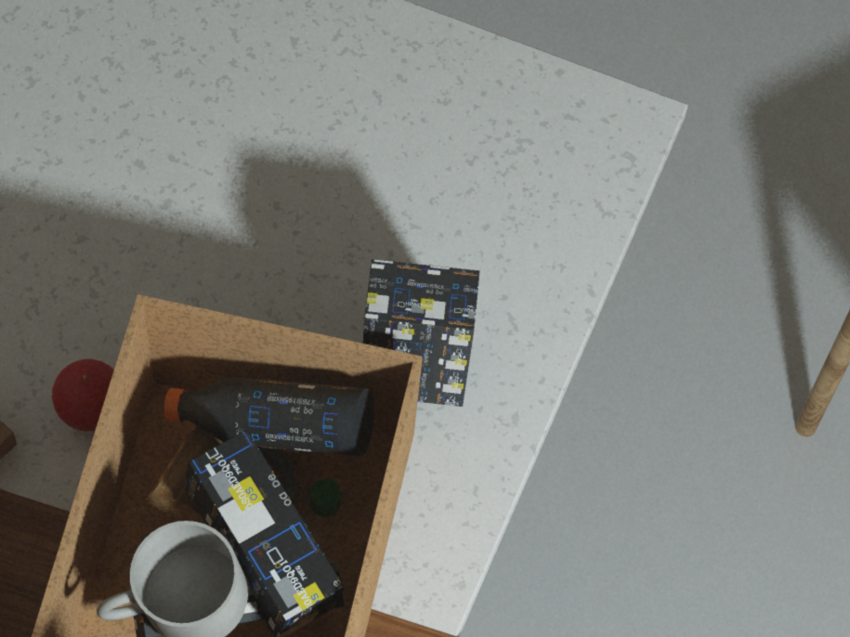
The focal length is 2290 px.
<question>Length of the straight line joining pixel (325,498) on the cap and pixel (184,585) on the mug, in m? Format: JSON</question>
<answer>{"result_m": 0.2}</answer>
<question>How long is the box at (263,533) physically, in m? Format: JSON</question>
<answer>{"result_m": 0.17}</answer>
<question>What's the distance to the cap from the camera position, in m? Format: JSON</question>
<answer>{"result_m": 2.11}</answer>
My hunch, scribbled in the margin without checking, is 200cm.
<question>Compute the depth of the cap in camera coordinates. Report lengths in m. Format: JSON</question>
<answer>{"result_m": 2.11}</answer>
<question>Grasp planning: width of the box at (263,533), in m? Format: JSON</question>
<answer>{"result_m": 0.06}</answer>
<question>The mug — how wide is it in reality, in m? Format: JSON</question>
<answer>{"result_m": 0.1}</answer>
